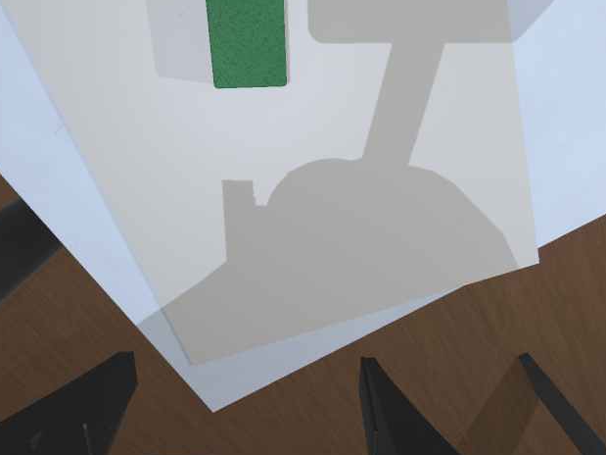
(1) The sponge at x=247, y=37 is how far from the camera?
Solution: Around 32.8 centimetres
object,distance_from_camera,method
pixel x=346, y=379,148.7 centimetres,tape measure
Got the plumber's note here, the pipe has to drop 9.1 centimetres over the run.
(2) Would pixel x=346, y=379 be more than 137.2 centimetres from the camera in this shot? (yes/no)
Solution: Yes
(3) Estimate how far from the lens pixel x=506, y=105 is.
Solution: Around 38.7 centimetres
